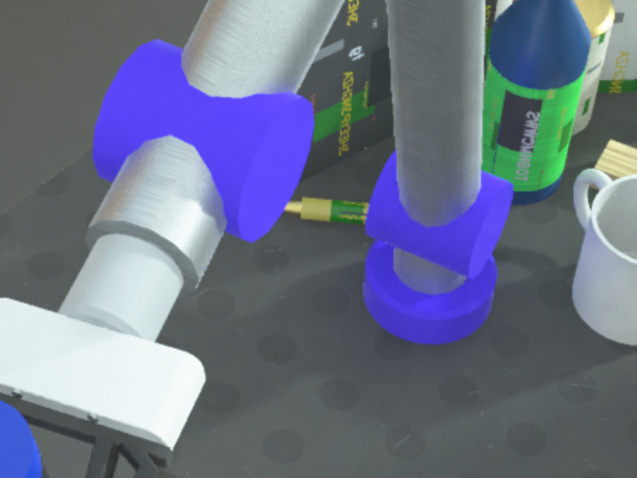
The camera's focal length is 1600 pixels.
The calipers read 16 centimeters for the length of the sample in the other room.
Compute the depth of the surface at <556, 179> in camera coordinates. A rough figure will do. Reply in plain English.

About 120 centimeters from the camera.

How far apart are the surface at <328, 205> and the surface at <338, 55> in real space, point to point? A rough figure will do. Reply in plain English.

About 11 centimeters.

